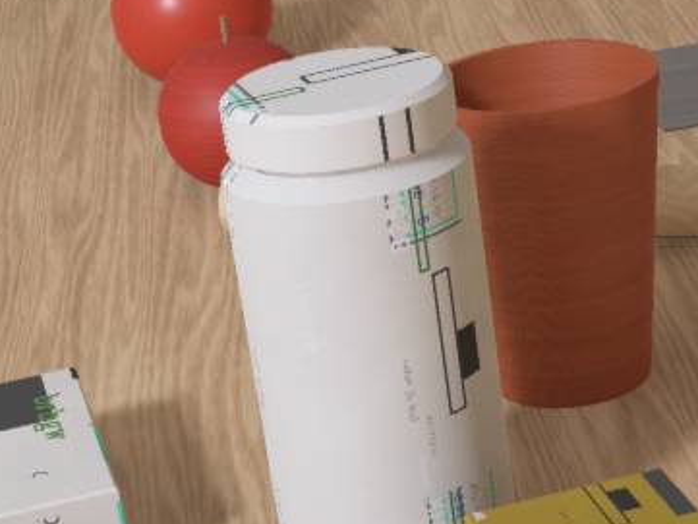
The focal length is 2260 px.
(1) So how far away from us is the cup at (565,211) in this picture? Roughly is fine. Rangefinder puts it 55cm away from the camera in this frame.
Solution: 55cm
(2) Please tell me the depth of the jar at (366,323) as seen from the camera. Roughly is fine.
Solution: 46cm
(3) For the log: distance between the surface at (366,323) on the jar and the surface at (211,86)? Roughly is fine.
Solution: 30cm
